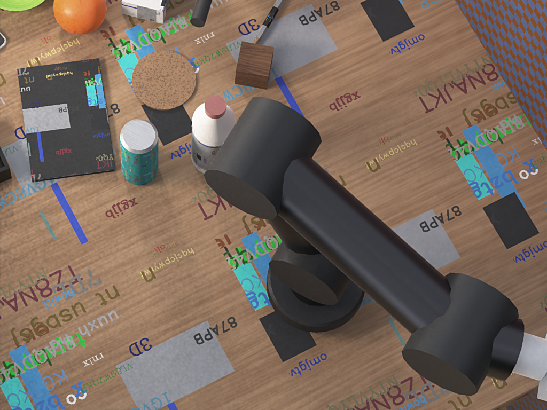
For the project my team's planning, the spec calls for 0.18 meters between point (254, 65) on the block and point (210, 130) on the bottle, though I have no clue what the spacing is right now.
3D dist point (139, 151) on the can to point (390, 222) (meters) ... 0.39
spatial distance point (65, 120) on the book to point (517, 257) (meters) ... 0.69
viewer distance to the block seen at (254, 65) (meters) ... 3.11
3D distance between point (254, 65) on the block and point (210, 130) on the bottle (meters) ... 0.19
